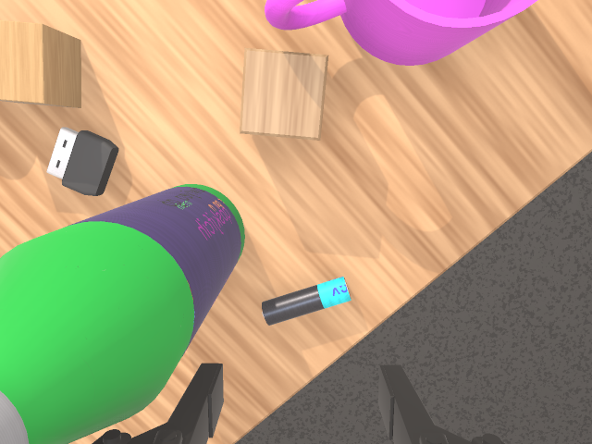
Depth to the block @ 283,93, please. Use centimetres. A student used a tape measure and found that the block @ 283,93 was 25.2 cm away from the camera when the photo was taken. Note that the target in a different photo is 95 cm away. No need to estimate: it's 25.2 cm.
